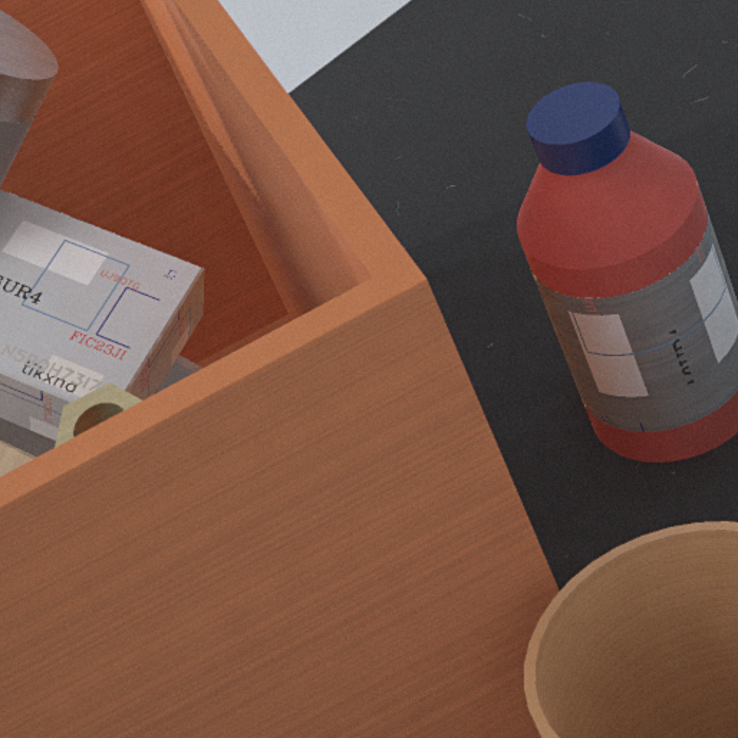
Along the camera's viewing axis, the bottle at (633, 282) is 32.1 in out.
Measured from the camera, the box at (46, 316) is 30.5 in away.
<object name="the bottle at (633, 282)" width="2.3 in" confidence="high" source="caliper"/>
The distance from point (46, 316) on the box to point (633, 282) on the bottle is 7.5 in.
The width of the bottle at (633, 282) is 2.3 in.
